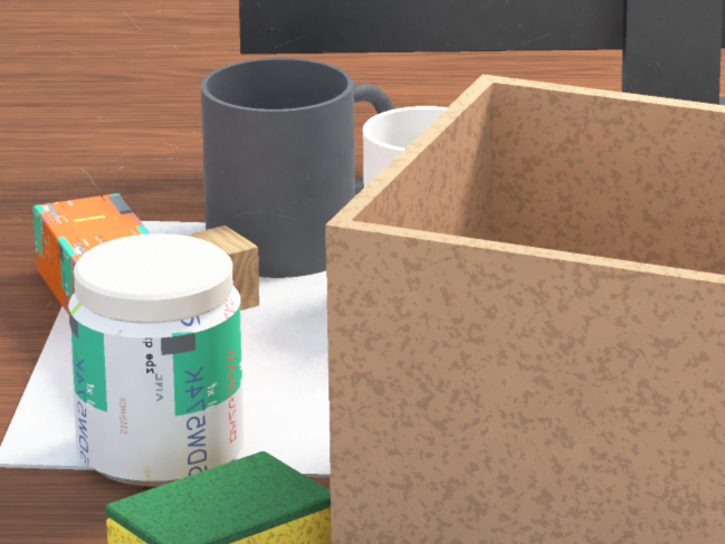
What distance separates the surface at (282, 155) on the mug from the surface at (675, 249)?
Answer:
0.9 ft
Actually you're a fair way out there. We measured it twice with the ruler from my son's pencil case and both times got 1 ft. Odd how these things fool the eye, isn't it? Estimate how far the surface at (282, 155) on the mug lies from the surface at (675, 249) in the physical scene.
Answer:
1 ft
